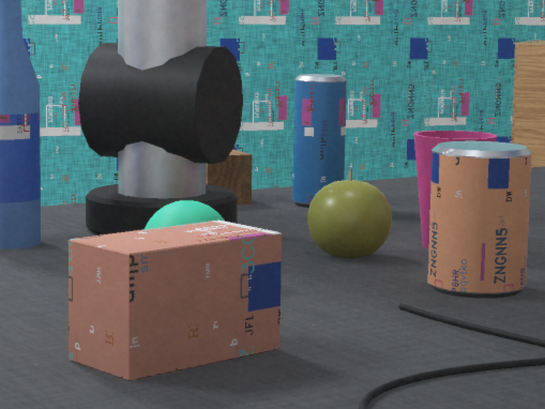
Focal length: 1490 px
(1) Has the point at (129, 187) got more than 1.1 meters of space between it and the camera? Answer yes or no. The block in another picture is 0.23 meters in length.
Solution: yes
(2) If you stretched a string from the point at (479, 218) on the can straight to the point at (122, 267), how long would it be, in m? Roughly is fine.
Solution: They're about 0.34 meters apart.
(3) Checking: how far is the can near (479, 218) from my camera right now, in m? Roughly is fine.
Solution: Roughly 1.09 meters from the viewpoint.
